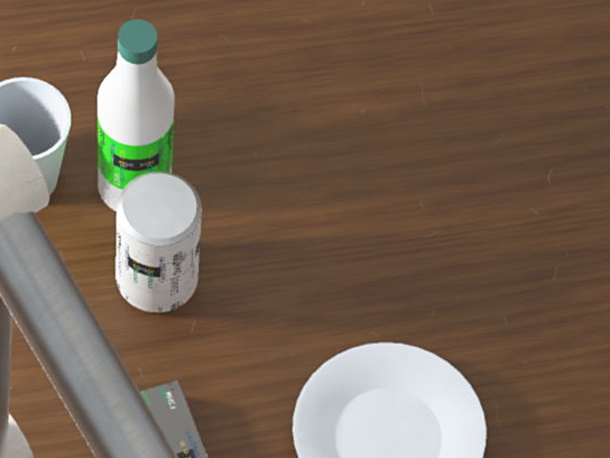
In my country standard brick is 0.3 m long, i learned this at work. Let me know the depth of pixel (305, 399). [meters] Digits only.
2.86
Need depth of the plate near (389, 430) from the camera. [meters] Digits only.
2.87
